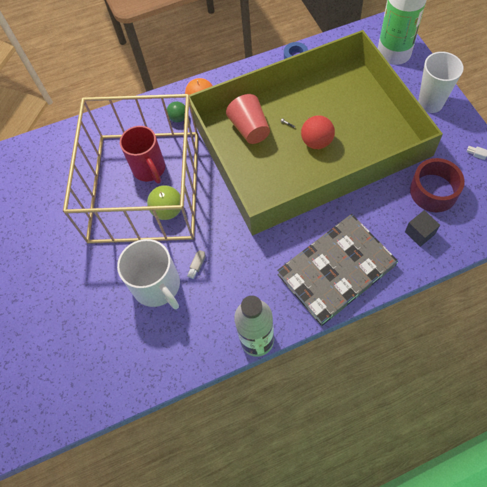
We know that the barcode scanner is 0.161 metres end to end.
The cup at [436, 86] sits 1.084 metres from the camera.
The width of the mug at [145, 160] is 0.062 metres.
